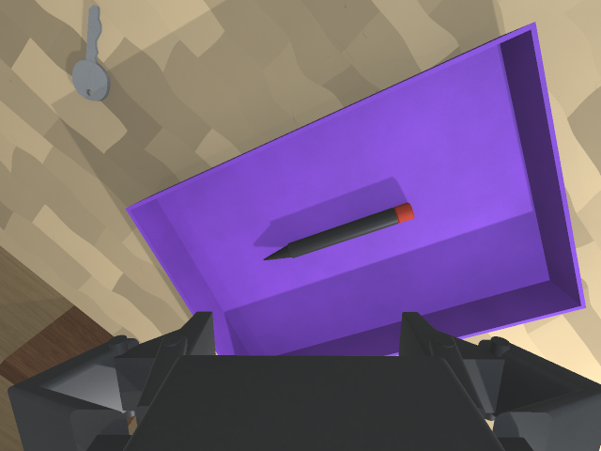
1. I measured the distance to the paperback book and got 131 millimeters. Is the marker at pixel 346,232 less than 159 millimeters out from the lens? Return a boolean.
false
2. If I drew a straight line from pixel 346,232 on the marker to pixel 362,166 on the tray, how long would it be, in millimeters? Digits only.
46
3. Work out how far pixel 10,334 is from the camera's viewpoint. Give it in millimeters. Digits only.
1584
